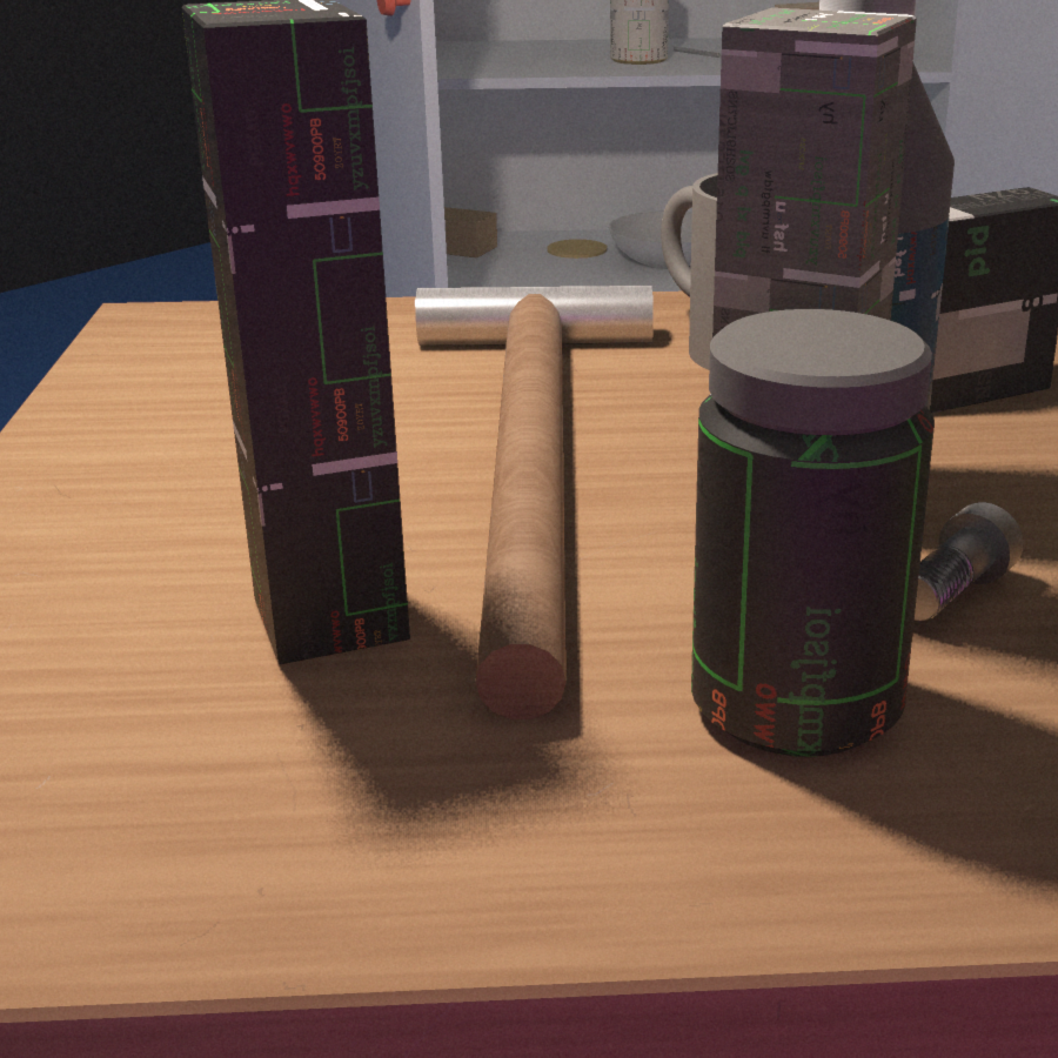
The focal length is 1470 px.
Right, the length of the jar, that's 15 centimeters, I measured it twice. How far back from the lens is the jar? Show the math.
True size ≈ 15.0 cm (your figure)
Endpoints: (806, 756), (819, 310)
Size in the image = √((819 - 806)² + (756 - 310)²) = 446 px
Distance = focal length · true size / size in the image = 1470 · 15.0 / 446 = 49.4 cm
